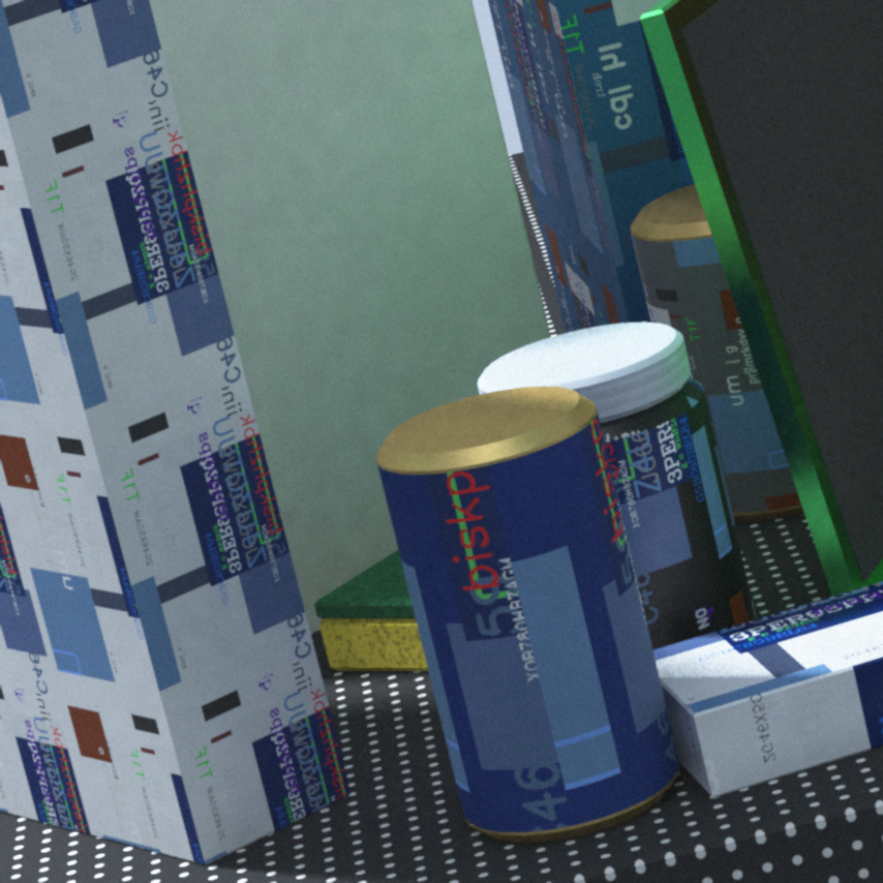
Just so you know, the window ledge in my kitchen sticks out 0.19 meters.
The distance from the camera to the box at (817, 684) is 1.33 meters.
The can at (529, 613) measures 0.07 meters across.
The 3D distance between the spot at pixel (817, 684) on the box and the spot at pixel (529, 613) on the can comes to 0.09 meters.
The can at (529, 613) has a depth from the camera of 1.3 meters.
